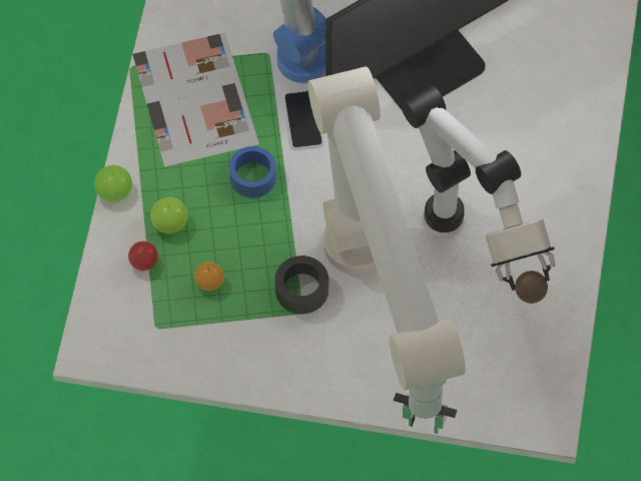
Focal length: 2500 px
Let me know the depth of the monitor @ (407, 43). 5.32 metres
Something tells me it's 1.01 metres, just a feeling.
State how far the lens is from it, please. 5.32 metres
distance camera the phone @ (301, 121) 5.4 metres
